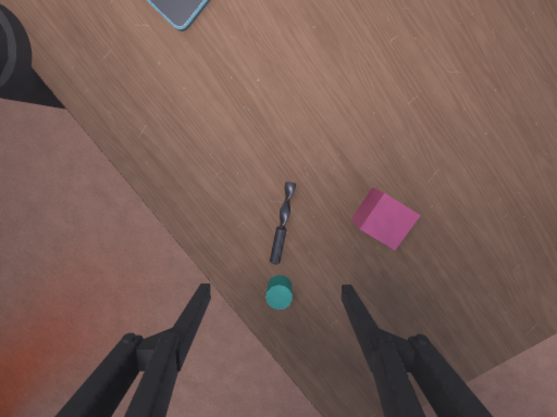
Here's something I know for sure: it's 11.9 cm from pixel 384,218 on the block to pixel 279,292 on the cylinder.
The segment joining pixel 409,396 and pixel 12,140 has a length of 131.5 cm.
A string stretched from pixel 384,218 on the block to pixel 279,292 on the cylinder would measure 11.9 cm.
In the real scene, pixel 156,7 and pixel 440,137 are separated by 27.5 cm, point to point.
